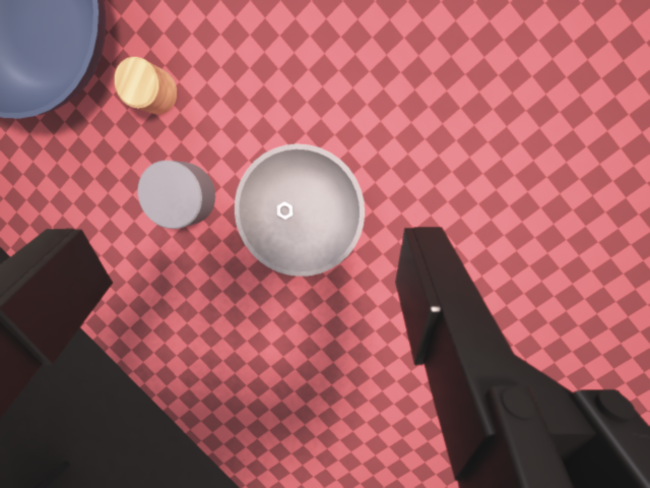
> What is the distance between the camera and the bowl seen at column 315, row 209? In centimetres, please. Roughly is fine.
It's 21 cm away.
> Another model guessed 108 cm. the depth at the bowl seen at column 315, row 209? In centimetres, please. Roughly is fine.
The camera is 21 cm from the bowl seen at column 315, row 209.
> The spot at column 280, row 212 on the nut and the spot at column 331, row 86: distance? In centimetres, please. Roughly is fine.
roughly 8 cm
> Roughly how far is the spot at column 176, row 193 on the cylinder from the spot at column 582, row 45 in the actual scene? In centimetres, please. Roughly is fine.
They're about 25 cm apart.
